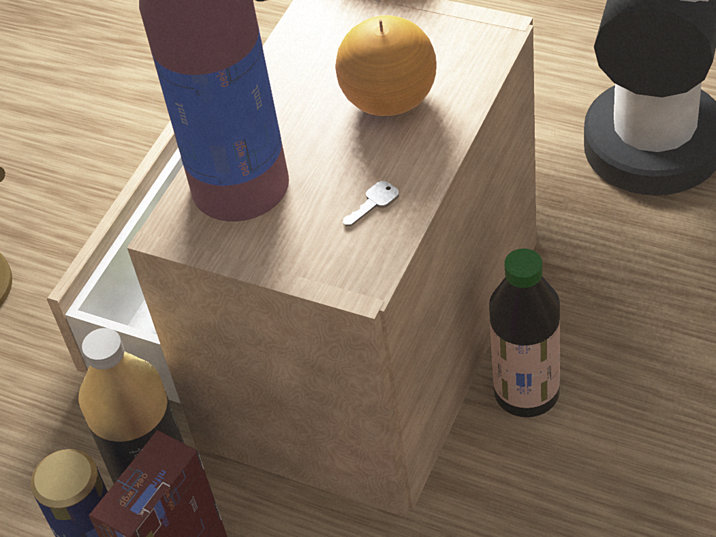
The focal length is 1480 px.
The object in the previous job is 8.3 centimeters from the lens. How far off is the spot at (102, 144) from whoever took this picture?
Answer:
Depth: 156.7 centimeters.
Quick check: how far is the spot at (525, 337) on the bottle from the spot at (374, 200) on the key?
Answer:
Looks like 19.5 centimeters.
